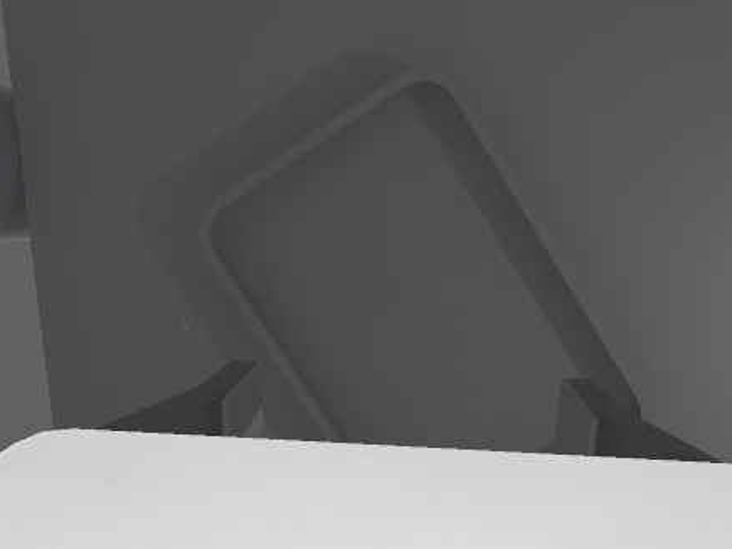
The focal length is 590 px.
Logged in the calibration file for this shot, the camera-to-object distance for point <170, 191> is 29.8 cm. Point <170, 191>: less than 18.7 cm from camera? no
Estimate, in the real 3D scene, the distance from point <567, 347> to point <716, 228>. 9 cm
